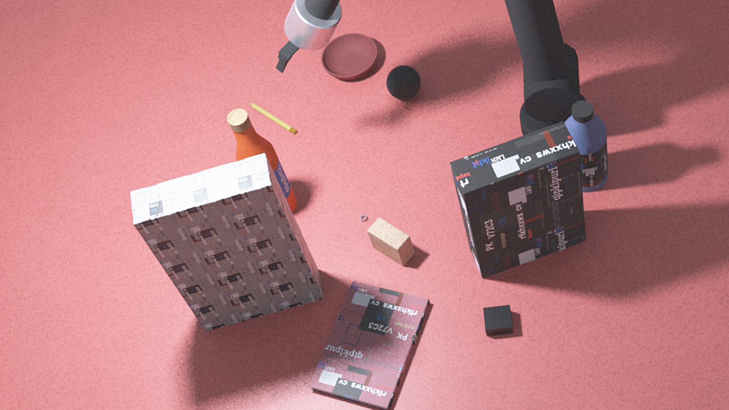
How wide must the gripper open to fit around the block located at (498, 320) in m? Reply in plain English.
It's about 0.04 m across.

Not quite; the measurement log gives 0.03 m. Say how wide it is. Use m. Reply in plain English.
0.03 m wide.

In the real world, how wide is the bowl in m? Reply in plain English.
0.07 m wide.

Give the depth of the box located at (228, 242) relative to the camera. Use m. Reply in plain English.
1.2 m.

